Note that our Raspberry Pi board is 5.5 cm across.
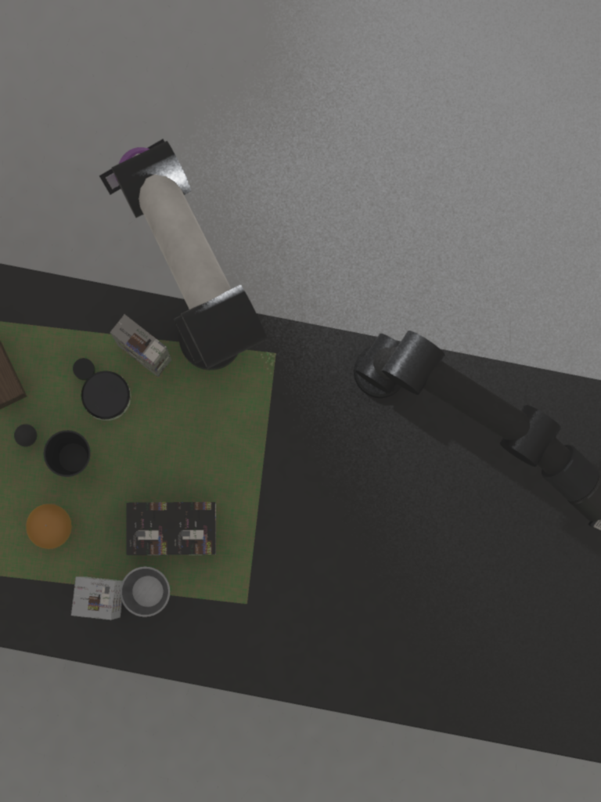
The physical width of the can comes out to 9 cm.
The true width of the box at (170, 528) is 9 cm.
